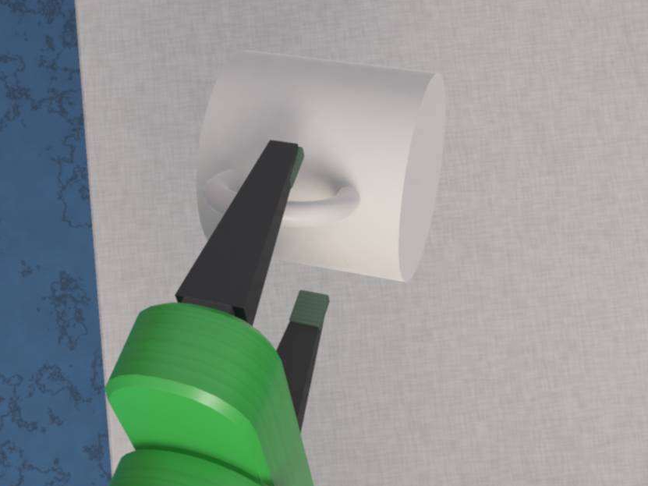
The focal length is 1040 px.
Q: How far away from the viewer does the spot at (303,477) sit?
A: 15.5 in
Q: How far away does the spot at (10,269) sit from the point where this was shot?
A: 60.8 in
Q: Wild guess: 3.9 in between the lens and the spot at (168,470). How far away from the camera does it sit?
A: 13.2 in
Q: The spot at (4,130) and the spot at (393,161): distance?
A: 51 in
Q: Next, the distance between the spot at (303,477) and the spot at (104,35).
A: 19.8 in
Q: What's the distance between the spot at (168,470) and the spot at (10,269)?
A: 50.4 in
